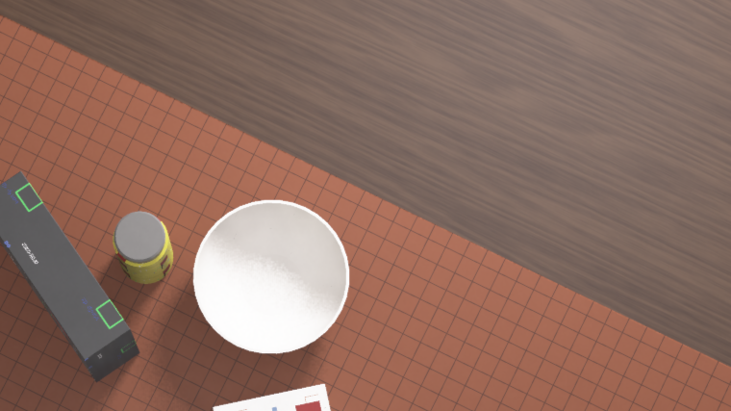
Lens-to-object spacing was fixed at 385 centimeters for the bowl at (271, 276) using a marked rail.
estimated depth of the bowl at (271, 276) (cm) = 385
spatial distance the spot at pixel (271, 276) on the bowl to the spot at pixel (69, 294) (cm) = 30
